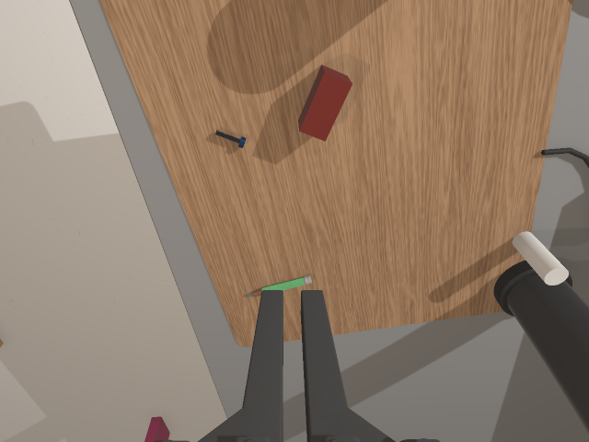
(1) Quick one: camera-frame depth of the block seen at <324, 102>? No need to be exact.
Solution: 34 cm
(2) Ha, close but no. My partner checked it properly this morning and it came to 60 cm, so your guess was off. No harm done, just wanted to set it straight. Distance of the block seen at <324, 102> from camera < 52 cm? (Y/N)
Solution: N
